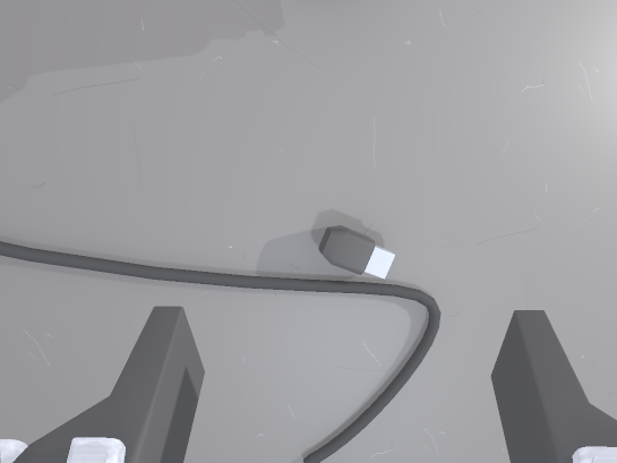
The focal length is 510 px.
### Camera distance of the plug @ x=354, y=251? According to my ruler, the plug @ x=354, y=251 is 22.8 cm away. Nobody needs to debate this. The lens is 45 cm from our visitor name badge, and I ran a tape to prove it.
22.8 cm

